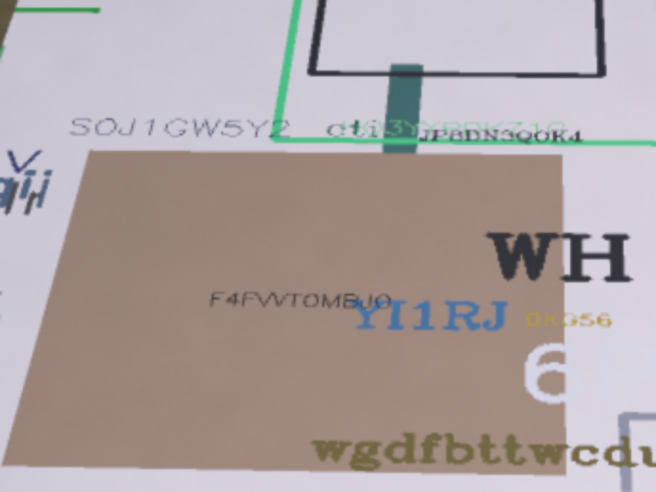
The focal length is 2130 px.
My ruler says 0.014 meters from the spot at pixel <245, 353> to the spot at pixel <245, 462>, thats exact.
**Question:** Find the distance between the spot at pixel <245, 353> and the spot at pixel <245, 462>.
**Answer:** 0.014 meters

